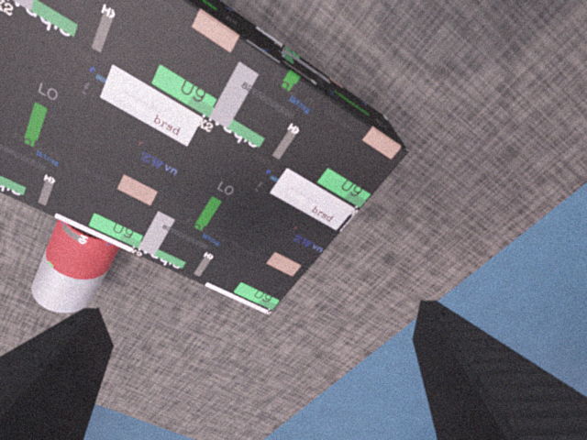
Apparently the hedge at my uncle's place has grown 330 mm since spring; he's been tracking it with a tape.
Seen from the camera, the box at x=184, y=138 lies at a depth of 147 mm.
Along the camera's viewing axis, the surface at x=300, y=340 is 277 mm out.
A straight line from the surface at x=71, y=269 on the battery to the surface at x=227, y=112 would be 125 mm long.
